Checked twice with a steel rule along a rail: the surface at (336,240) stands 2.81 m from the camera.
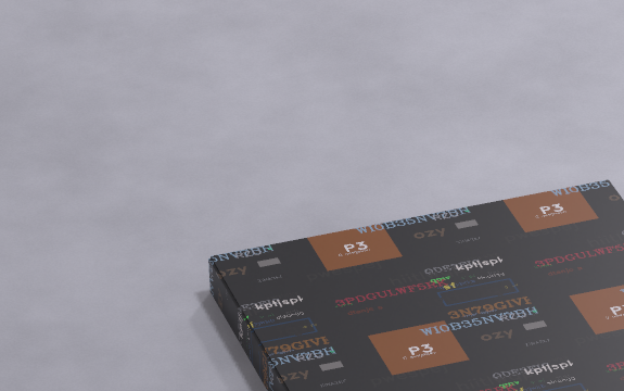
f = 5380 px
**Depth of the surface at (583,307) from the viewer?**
2.74 m

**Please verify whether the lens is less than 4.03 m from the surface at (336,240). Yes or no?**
yes

